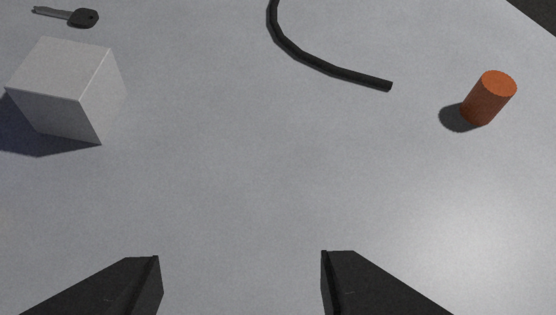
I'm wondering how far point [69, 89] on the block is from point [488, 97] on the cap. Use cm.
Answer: around 25.7 cm
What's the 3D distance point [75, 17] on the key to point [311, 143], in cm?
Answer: around 20.7 cm
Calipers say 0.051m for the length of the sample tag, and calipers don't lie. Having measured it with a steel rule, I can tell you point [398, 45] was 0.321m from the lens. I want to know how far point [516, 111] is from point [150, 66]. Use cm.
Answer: around 27.1 cm
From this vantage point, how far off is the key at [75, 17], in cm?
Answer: around 30.4 cm
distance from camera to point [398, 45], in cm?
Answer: 32.1 cm
